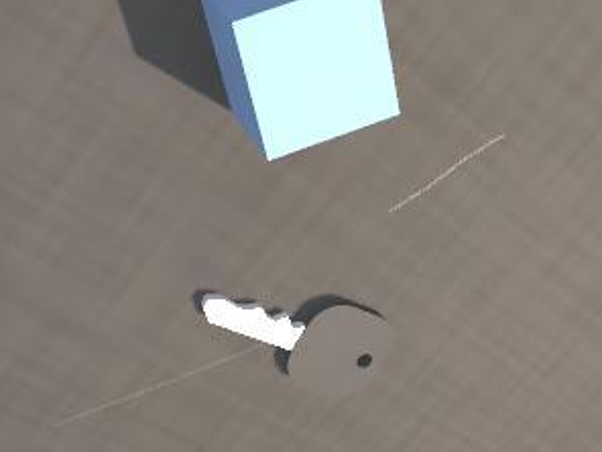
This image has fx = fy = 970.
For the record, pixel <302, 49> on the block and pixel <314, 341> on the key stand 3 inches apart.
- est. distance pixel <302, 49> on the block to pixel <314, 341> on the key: 3 inches
